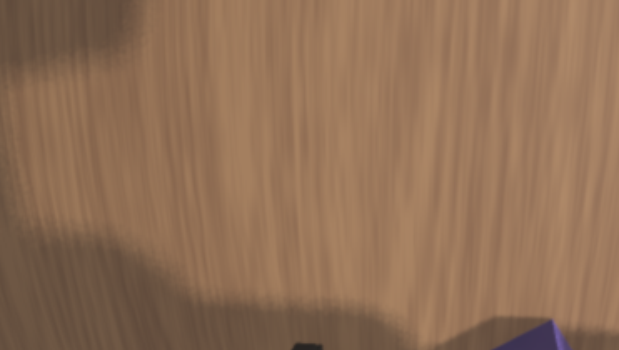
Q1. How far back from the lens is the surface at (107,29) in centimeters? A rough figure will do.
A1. 15 cm

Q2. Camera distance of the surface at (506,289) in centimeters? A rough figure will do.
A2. 13 cm

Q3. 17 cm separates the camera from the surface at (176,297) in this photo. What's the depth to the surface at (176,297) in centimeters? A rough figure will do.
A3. 17 cm

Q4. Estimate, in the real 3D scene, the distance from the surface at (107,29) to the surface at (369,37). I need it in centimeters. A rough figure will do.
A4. 8 cm

